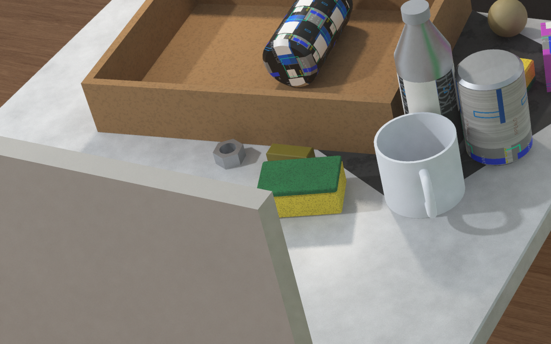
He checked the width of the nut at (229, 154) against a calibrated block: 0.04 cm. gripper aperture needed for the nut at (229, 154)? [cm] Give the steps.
0.04 cm can't be right, so I'll go by the picture.
Depth: about 166.7 cm
Opposite edges: (214, 158), (244, 149)
Size in pixels = sqrt((244 - 214)^2 + (158 - 149)^2) = 31 px
Focal length: about 1430 px
Real size = depth * size in pixels / focal length = 166.7 * 31 / 1430 = 3.6 cm
